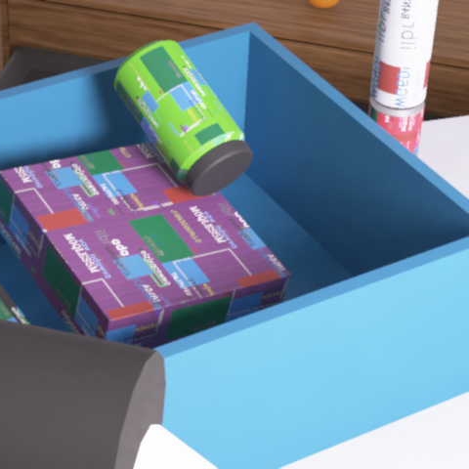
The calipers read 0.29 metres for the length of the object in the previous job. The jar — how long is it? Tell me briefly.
The span of the jar along its longest direction is 0.15 metres.
